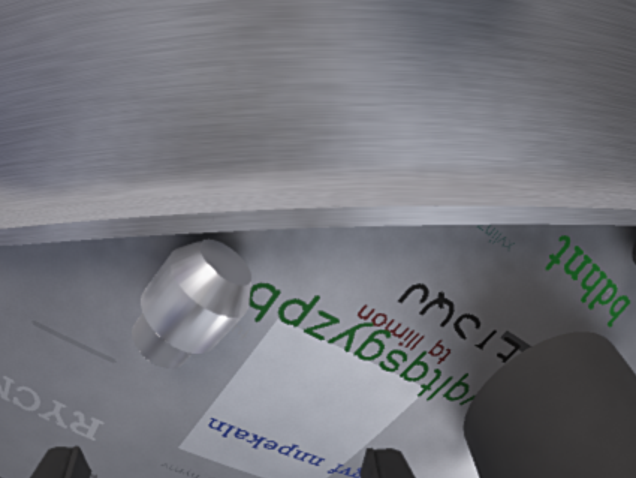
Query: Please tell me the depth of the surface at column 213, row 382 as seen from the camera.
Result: 14.8 cm.
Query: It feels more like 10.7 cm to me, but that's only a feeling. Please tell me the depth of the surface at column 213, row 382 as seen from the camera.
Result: 14.8 cm.
